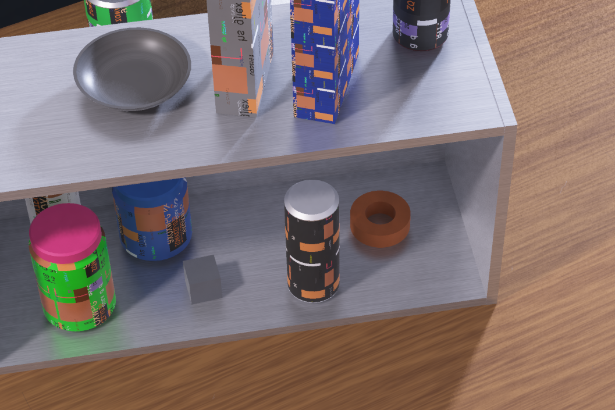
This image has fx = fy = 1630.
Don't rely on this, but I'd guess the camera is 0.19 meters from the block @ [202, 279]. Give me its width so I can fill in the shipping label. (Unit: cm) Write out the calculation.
Distance ≈ 163.3 cm
Edges: (185, 283), (219, 275)
Size in pixels = √((219 − 185)² + (283 − 275)²) = 35 px
Physical size = distance × size in pixels ÷ focal length = 163.3 × 35 ÷ 1630 = 3.5 cm
